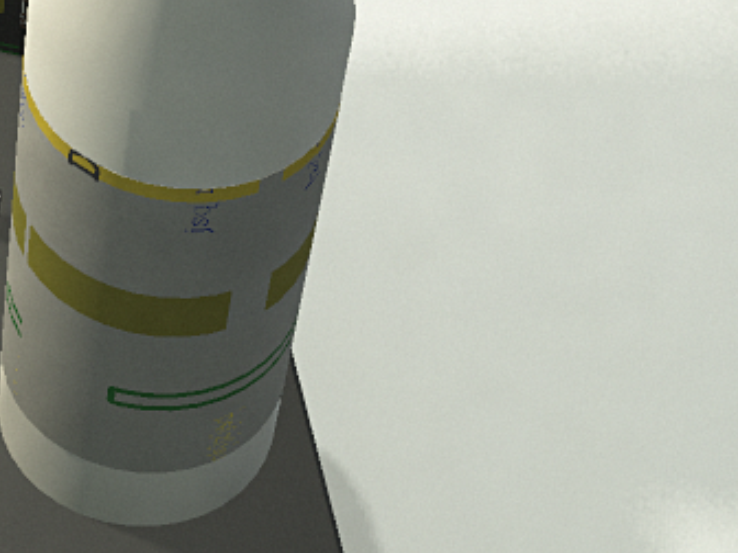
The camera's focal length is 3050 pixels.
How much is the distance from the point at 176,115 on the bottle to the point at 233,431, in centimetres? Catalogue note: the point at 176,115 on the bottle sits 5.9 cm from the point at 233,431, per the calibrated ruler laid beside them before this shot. 5.9 cm
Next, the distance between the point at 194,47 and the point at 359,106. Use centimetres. 20.8 cm
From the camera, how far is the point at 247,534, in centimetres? 35.9 cm
